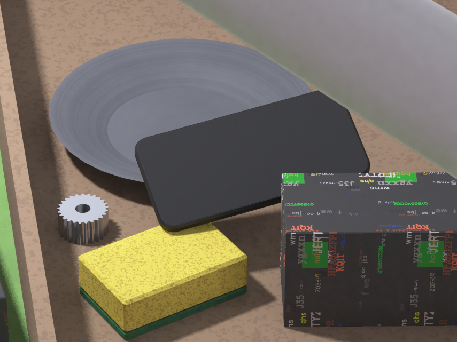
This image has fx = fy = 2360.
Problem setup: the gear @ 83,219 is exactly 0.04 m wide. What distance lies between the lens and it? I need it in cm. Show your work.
Actual span = 4.0 cm, as given
Edge pixels: (57, 220), (108, 218)
Span in the image = √((108 - 57)² + (220 - 218)²) = 51 px
Depth = focal length × actual span / span in the image = 2360 × 4.0 / 51 = 185.1 cm
